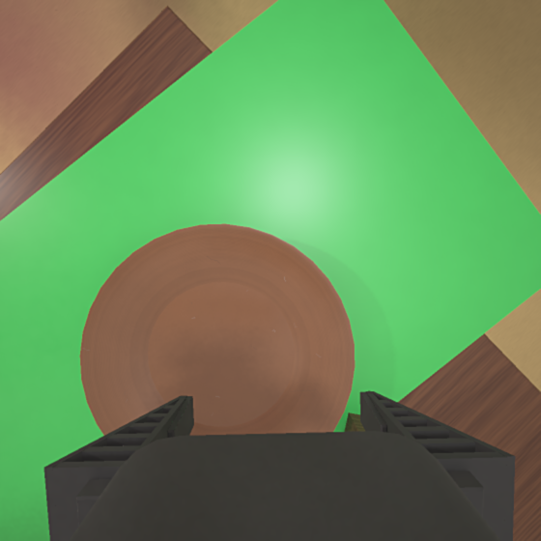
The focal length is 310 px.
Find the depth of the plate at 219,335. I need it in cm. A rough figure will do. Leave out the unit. 22
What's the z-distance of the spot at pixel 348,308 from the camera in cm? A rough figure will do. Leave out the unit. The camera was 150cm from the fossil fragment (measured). 23
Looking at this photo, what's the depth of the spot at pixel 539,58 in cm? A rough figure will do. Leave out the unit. 115
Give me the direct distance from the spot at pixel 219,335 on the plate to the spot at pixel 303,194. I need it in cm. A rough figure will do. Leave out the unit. 12
